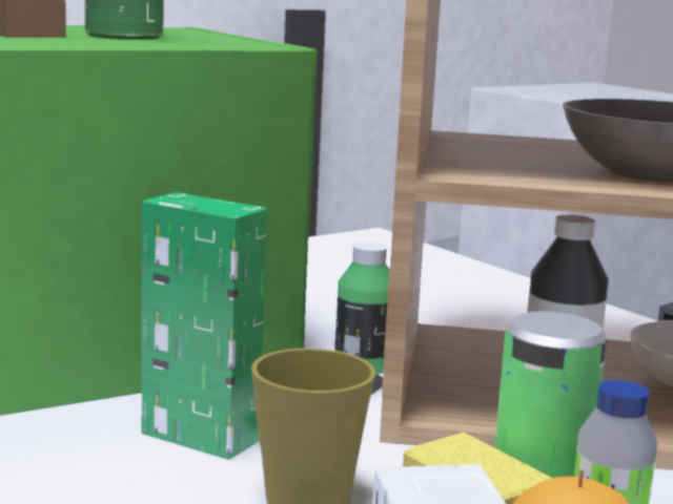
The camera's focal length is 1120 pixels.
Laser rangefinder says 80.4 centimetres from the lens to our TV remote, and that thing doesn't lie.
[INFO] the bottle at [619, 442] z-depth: 66.9 centimetres
